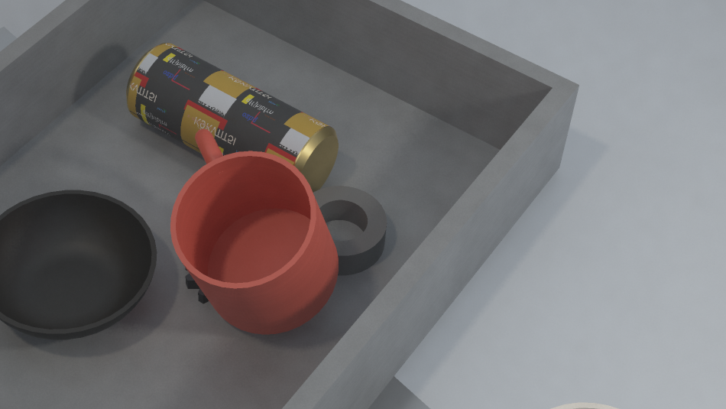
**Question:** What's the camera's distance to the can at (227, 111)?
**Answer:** Approximately 0.85 m.

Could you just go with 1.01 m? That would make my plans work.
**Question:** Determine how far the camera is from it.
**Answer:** Approximately 0.85 m.

